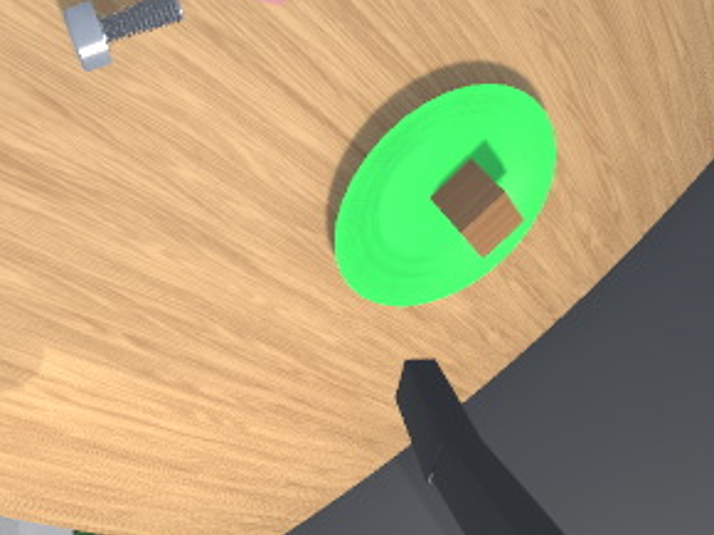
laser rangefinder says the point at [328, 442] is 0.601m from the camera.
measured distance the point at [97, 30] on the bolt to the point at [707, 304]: 0.581m
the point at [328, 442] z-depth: 0.601m
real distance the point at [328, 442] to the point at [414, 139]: 0.345m
